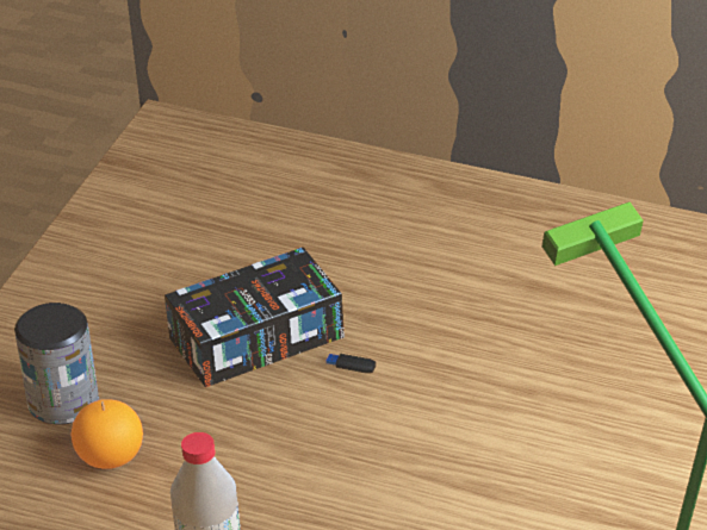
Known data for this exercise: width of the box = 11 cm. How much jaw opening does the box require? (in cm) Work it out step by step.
True span = 11.0 cm (your figure)
Answer: 11.0 cm
